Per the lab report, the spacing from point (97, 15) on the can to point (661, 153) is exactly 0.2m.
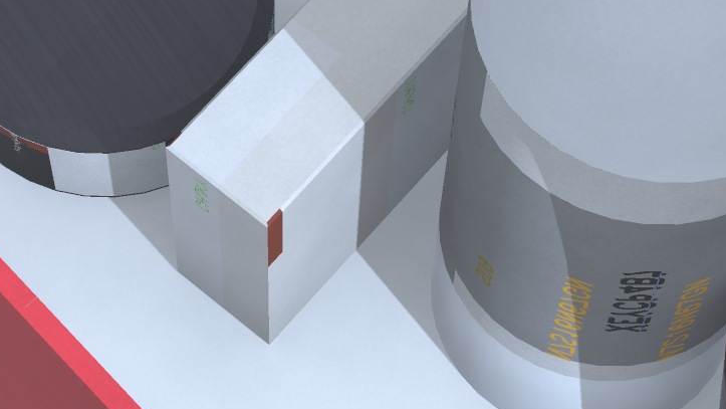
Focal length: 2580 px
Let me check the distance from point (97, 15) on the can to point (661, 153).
0.2m
